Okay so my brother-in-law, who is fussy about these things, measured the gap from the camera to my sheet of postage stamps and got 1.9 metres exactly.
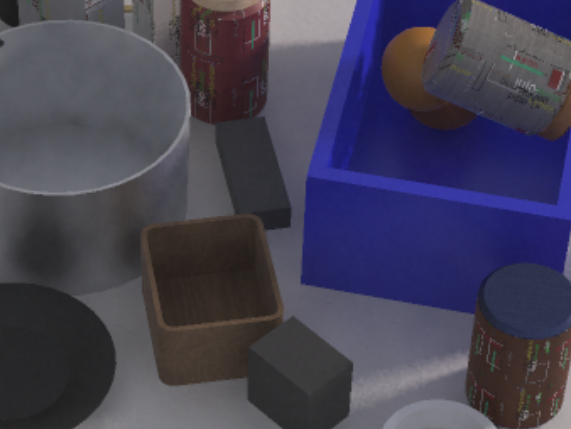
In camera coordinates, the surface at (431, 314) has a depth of 1.78 metres.
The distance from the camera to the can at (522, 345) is 1.63 metres.
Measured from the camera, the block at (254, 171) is 1.85 metres away.
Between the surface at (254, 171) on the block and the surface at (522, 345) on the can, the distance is 0.32 metres.
